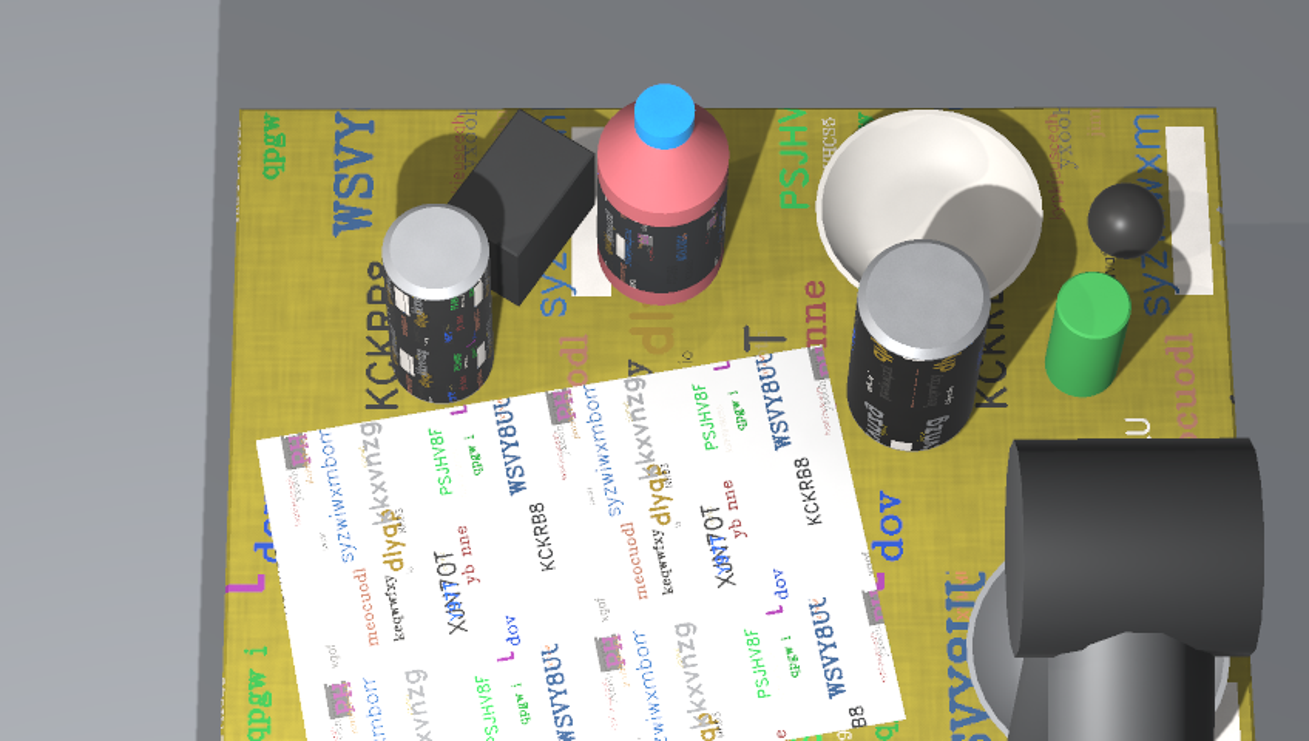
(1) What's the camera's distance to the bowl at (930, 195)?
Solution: approx. 2.6 metres
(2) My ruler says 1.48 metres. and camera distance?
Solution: 1.48 metres
